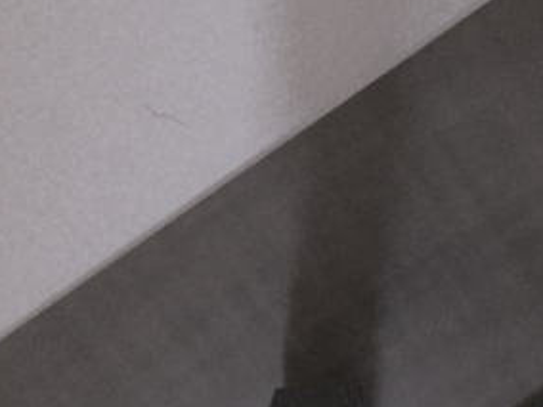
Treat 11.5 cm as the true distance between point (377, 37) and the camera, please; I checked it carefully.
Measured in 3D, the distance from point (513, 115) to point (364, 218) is 3.2 cm.
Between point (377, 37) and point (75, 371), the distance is 8.5 cm.
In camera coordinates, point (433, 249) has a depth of 12 cm.
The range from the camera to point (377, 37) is 11.5 cm.
